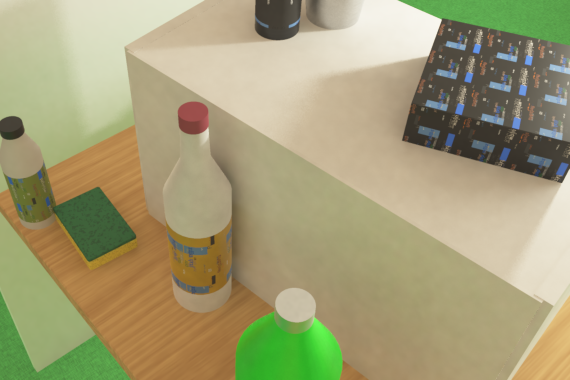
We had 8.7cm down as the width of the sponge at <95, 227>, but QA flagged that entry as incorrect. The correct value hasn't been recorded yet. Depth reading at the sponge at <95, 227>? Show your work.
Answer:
Real span ~ 7.6 cm
Edges: (71, 242), (117, 211)
Span in pixels = sqrt((117 - 71)**2 + (242 - 211)**2) = 55 px
Focal length ~ 680 px
Depth = focal length * real span / span in pixels = 680 * 7.6 / 55 = 94.0 cm
